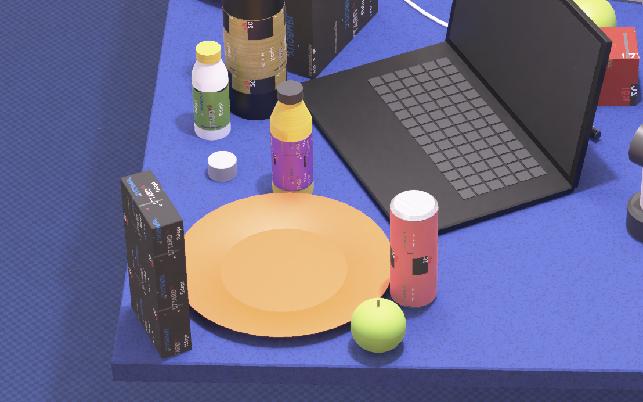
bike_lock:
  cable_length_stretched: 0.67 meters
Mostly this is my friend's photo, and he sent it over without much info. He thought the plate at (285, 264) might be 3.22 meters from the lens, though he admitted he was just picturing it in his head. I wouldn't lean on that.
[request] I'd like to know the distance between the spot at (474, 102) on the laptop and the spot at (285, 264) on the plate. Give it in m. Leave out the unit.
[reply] 0.37
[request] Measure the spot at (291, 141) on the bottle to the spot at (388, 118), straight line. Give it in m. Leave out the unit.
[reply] 0.2
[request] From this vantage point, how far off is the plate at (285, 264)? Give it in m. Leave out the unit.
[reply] 2.83
